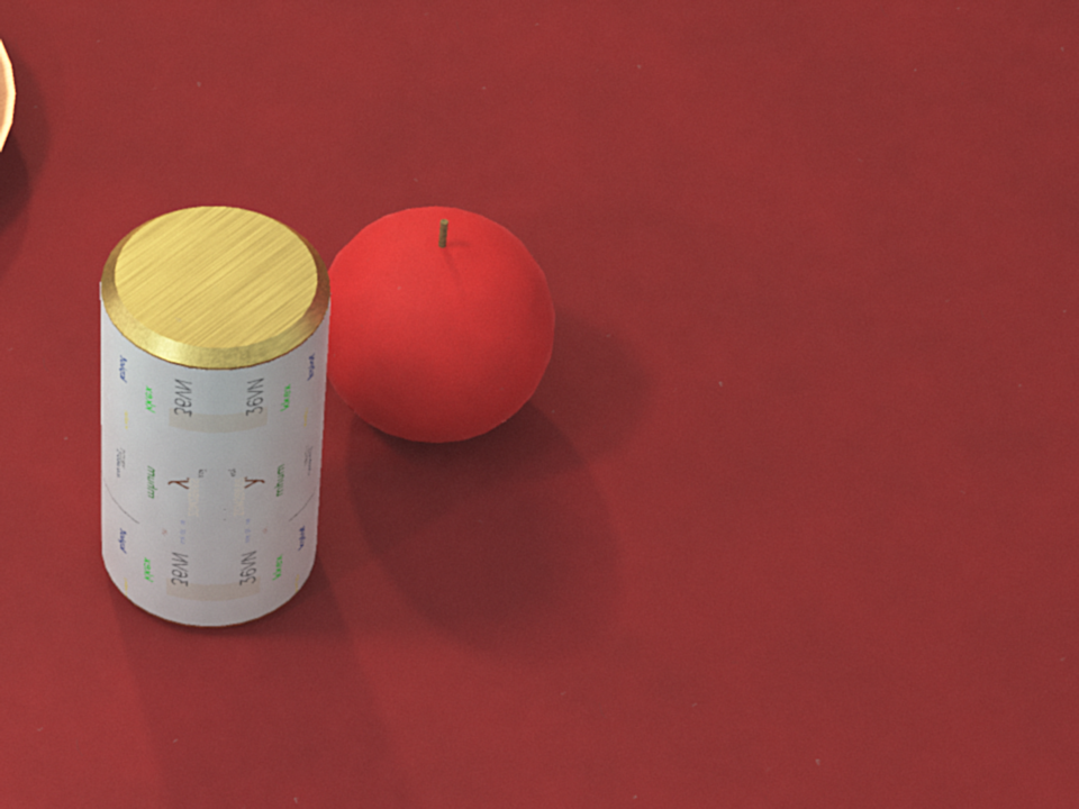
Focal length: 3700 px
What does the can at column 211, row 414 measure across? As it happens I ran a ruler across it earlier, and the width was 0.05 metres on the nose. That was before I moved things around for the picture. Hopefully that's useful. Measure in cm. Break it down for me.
Real size ≈ 5.0 cm (given)
There's nothing to calculate: the width is 5.0 cm.
